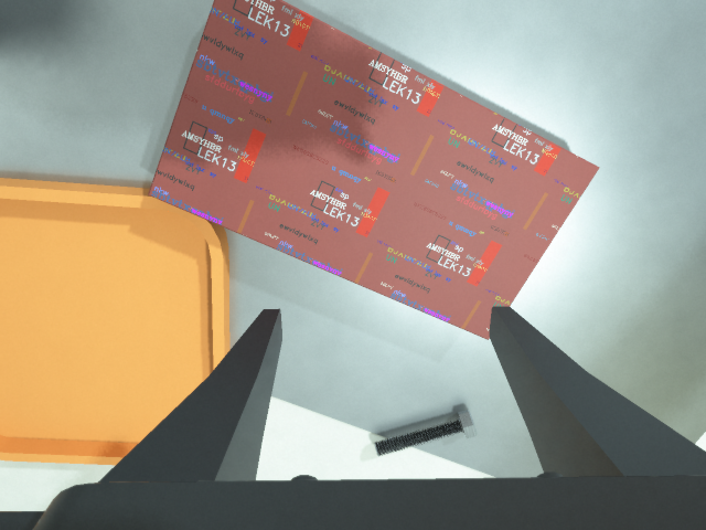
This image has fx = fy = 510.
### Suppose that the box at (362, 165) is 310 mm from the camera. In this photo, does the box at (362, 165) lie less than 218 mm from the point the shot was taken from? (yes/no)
No

